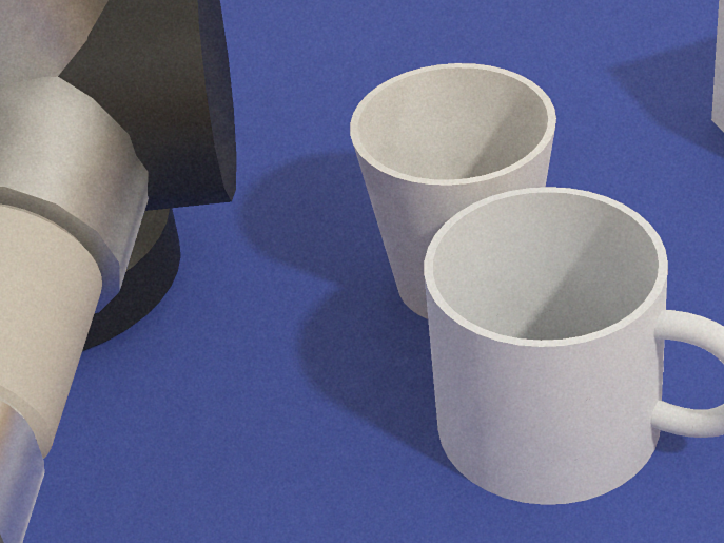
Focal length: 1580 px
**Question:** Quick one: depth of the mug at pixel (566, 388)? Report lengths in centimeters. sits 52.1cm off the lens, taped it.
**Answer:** The stated value is 52.1 centimeters.

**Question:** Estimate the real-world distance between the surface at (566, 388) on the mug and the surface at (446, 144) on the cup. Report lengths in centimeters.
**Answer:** Straight line: 15.9 centimeters.

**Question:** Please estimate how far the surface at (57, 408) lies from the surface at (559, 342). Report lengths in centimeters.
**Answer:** 16.6 centimeters

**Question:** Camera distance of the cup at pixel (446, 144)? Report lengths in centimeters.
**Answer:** The depth is 64.7 centimeters.

